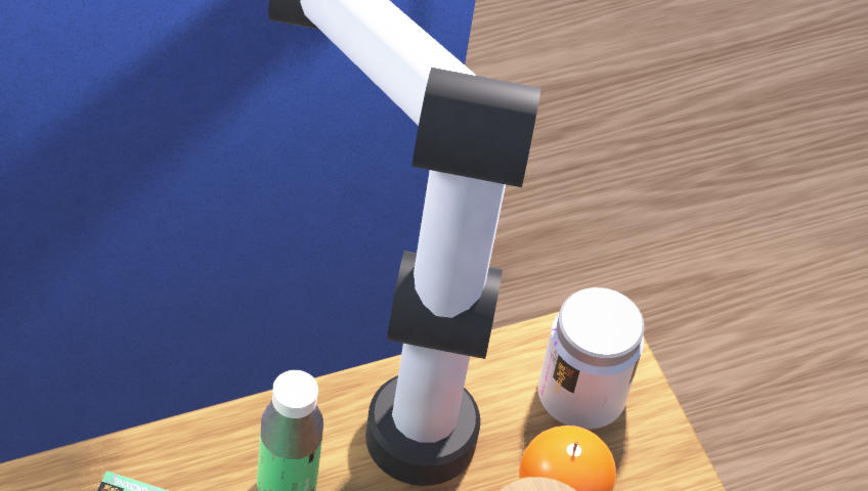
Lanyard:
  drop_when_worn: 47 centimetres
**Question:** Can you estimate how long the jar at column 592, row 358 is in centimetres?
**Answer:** 11 centimetres.

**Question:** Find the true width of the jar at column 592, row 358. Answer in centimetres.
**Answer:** 7 centimetres.

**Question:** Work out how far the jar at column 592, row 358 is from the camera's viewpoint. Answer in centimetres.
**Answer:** 156 centimetres.

